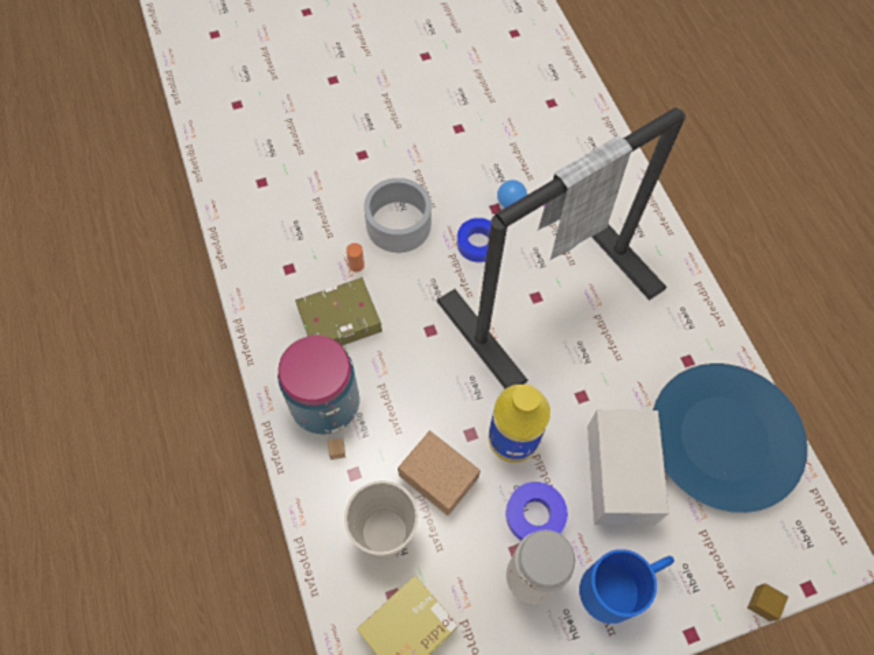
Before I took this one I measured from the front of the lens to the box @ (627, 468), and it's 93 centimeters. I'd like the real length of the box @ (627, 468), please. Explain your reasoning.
Distance ≈ 93.0 cm (from the question)
Opposite edges: (624, 411), (631, 524)
Apparent size = sqrt((631 - 624)^2 + (524 - 411)^2) = 113 px
Focal length ≈ 810 px
True size = distance * apparent size / focal length = 93.0 * 113 / 810 = 13.0 cm
